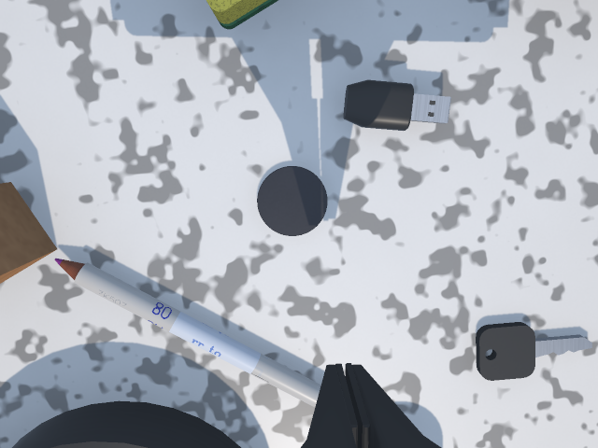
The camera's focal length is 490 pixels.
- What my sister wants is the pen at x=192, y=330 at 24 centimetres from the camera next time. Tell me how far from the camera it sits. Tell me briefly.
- Roughly 16.3 centimetres from the viewpoint.
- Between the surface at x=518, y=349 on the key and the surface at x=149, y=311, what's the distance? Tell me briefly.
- Around 12.7 centimetres, point to point.
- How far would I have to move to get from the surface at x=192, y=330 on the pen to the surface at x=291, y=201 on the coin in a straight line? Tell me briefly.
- Close to 5.4 centimetres.
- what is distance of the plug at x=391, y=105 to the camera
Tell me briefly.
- Roughly 15 centimetres from the viewpoint.
